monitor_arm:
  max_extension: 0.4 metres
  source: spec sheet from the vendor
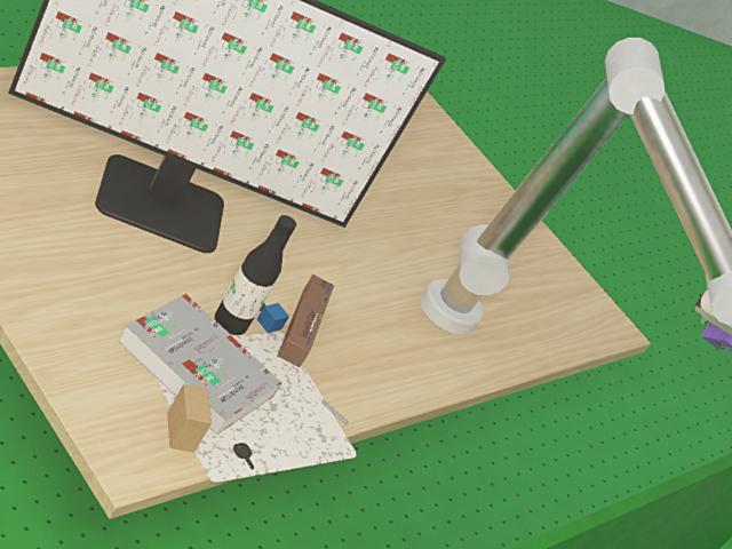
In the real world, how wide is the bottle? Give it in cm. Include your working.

Depth: about 226.6 cm
Edges: (241, 265), (273, 282)
Span in pixels = sqrt((273 - 241)^2 + (282 - 265)^2) = 36 px
Focal length: about 1430 px
Real span = depth * span in pixels / focal length = 226.6 * 36 / 1430 = 5.7 cm
